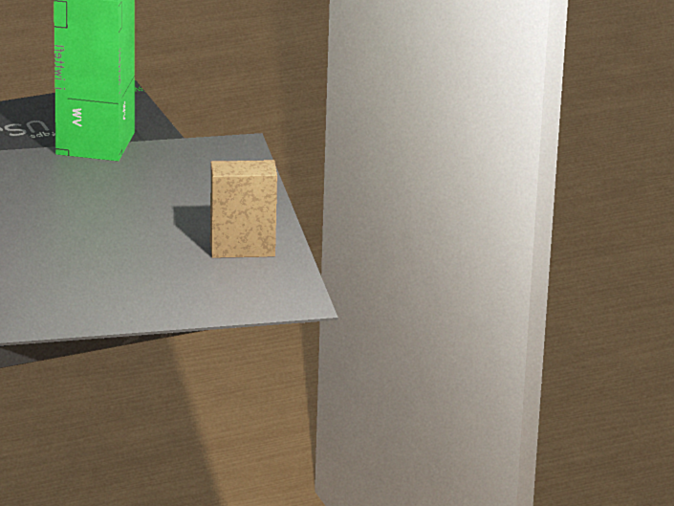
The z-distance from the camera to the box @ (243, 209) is 3.16 m.
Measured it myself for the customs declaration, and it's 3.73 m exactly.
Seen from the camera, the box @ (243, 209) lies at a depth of 3.73 m.
